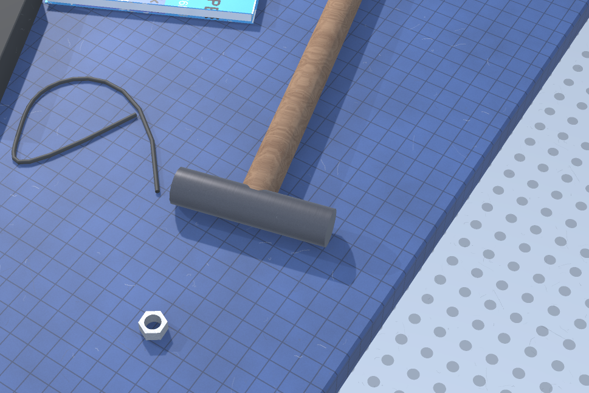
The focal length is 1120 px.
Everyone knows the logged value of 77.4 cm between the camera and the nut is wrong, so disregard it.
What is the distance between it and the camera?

It's about 70.9 cm away.

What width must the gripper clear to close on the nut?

1.8 cm, roughly.

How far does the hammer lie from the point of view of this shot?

It's roughly 78.5 cm from the lens.

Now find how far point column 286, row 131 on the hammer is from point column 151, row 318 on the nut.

The distance is about 16.6 cm.

